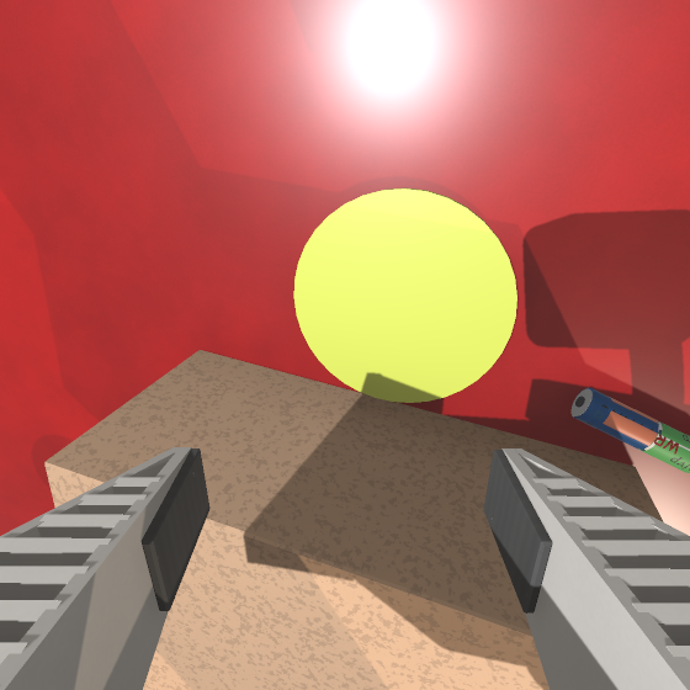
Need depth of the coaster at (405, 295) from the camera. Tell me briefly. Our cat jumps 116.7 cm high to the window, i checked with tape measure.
18.3 cm.
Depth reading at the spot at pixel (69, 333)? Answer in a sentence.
I'd estimate 25.3 cm.
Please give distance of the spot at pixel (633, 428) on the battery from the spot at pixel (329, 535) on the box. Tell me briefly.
Just about 12.9 cm.
